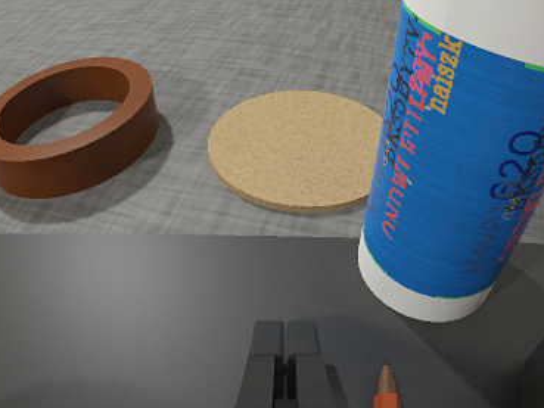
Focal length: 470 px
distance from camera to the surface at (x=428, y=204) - 5 in
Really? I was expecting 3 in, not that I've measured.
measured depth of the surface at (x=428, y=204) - 5 in
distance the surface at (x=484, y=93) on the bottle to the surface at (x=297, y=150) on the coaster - 5 in
